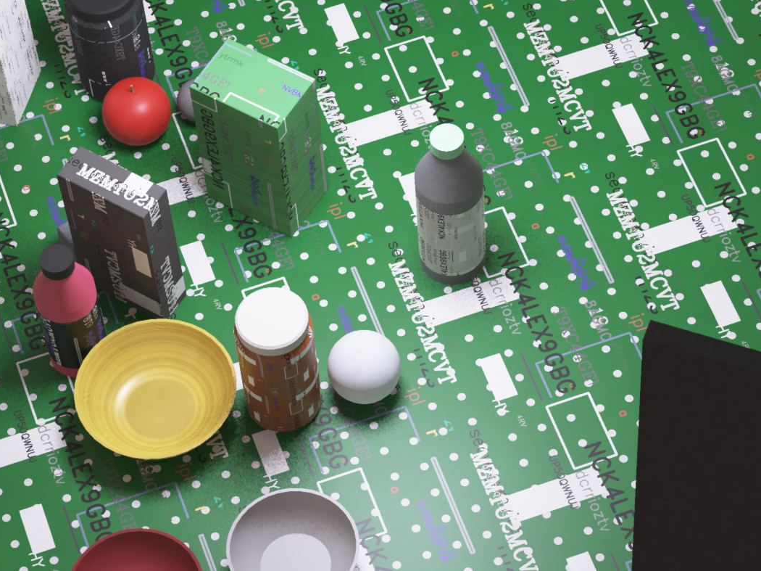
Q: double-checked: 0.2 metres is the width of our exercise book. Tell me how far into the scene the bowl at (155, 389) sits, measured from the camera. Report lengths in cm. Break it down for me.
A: Real span ≈ 14.6 cm
Edge pixels: (75, 403), (235, 374)
Apparent span = √((235 − 75)² + (403 − 374)²) = 163 px
Focal length ≈ 2960 px
Distance from the camera = focal length × real span / apparent span = 2960 × 14.6 / 163 = 265.1 cm
